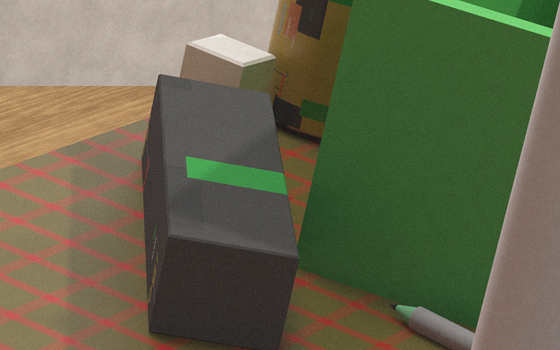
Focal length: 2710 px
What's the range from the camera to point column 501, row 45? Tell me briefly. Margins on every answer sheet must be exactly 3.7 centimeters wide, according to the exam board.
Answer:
Close to 101.2 centimeters.
